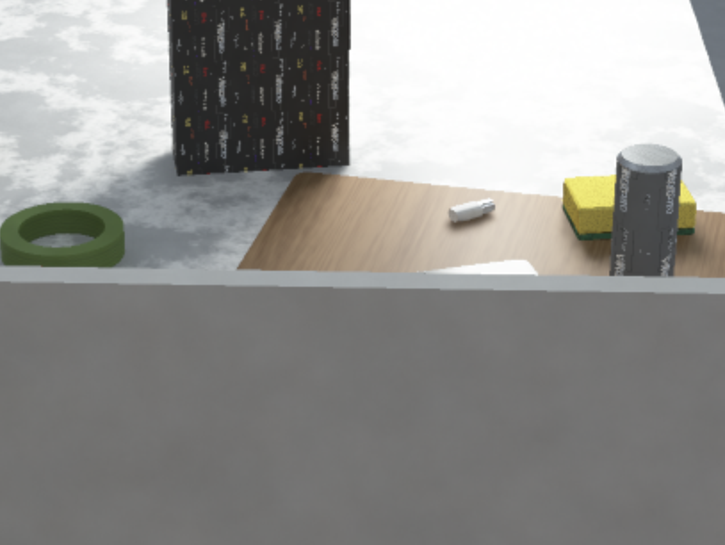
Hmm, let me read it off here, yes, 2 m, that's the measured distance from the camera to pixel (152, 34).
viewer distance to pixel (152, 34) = 2 m
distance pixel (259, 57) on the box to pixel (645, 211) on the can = 0.37 m
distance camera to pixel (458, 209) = 1.63 m
